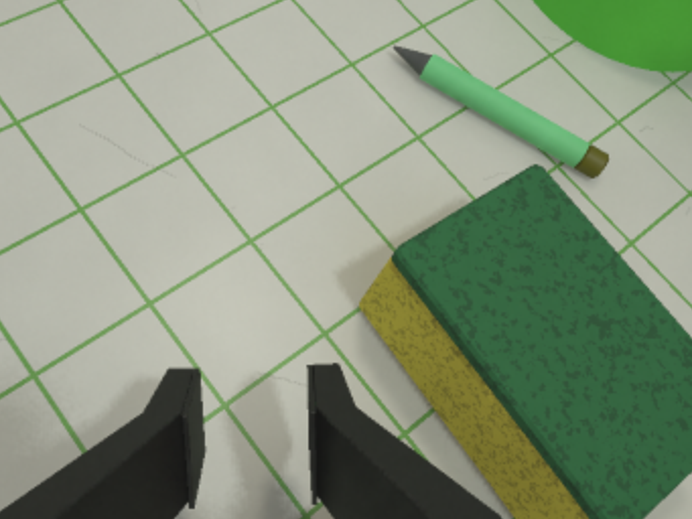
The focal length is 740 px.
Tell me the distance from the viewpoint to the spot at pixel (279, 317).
The depth is 22 cm.
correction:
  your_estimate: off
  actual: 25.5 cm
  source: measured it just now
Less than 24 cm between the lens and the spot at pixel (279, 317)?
No
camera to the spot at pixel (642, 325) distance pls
23.3 cm.
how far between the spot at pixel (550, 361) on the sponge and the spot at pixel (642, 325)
It comes to 3.5 cm.
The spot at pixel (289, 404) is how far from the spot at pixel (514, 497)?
Straight line: 7.7 cm.
